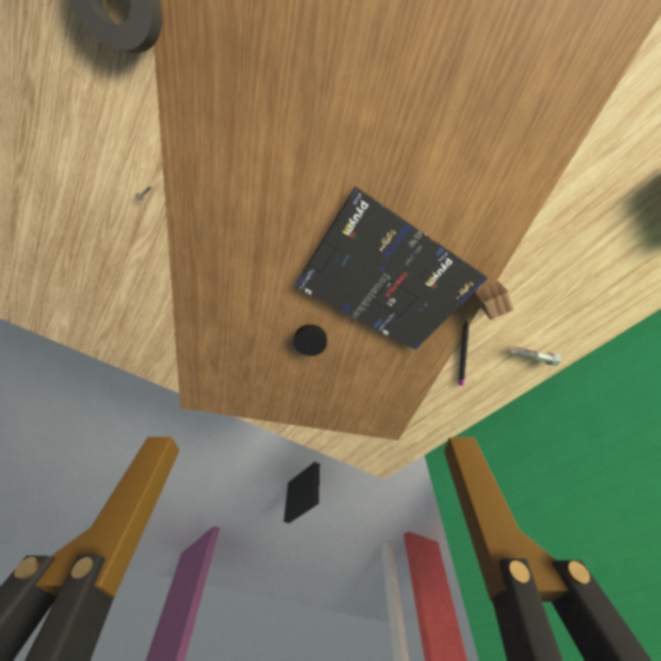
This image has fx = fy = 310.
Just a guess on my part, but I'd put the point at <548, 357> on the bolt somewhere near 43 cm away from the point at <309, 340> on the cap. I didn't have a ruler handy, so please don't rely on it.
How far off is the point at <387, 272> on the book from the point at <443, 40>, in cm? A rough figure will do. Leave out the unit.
21
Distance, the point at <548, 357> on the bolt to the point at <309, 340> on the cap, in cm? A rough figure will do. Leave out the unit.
35
